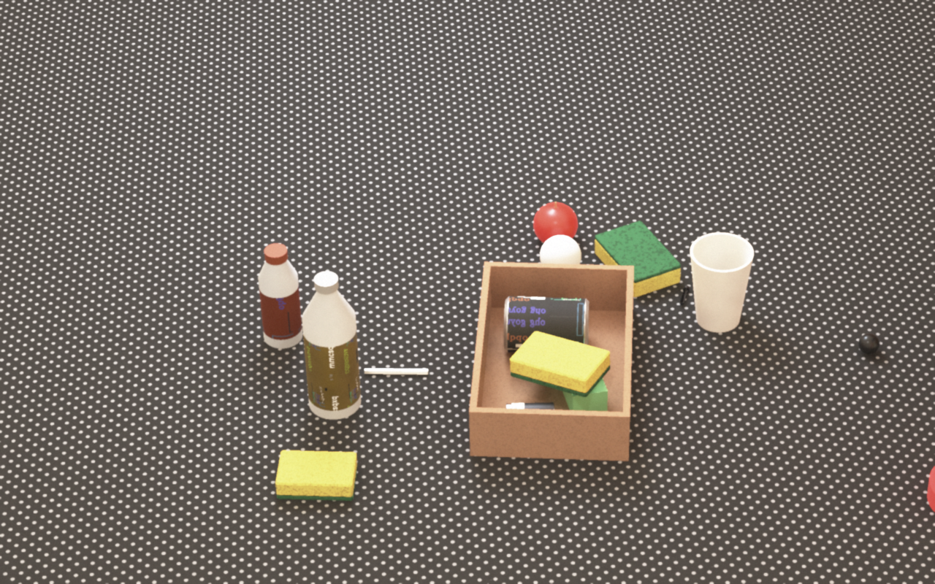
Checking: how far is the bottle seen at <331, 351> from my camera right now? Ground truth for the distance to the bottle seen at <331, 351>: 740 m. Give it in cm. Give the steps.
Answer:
740 m can't be right, so I'll go by the picture.
True span ≈ 6.5 cm
Edge pixels: (305, 347), (356, 343)
Span in the image = √((356 - 305)² + (347 - 343)²) = 51 px
Focal length ≈ 2430 px
Distance from the camera = focal length × true span / span in the image = 2430 × 6.5 / 51 = 309.7 cm
